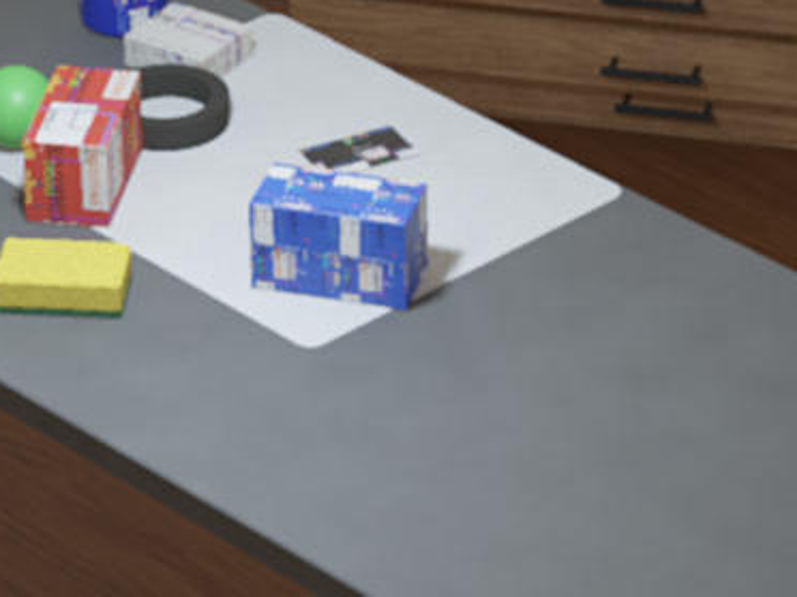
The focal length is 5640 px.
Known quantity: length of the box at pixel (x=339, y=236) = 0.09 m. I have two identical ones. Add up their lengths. That would be 0.18 m.
